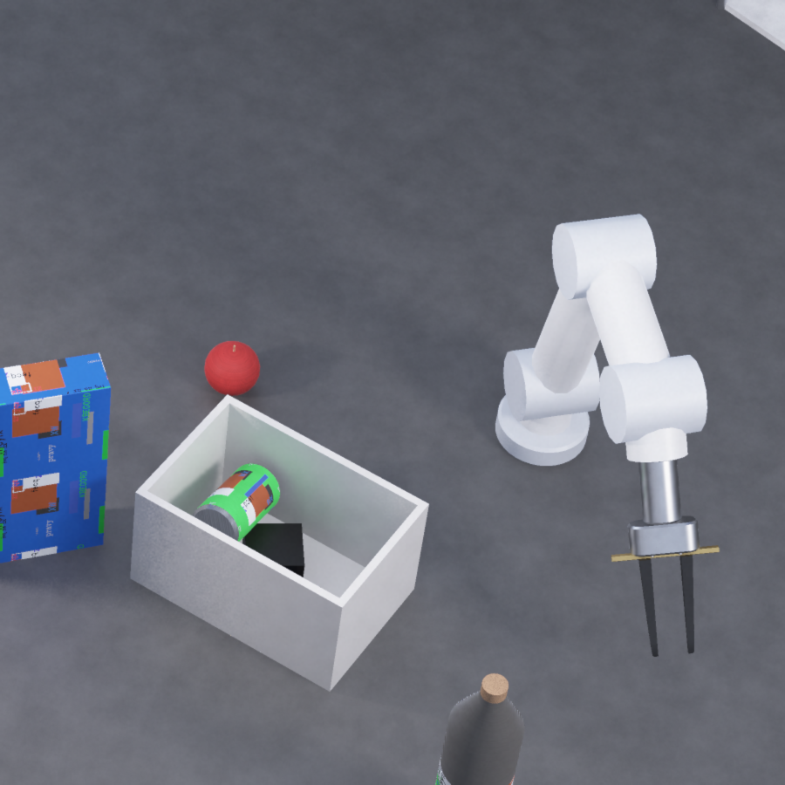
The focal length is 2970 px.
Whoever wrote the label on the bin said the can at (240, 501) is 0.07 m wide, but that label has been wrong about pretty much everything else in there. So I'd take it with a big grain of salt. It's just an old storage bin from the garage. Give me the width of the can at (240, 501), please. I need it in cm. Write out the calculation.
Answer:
Distance ~ 371.3 cm
Edge pixels: (222, 484), (258, 520)
Apparent size = sqrt((258 - 222)**2 + (520 - 484)**2) = 51 px
Real size = distance * apparent size / focal length = 371.3 * 51 / 2970 = 6.4 cm
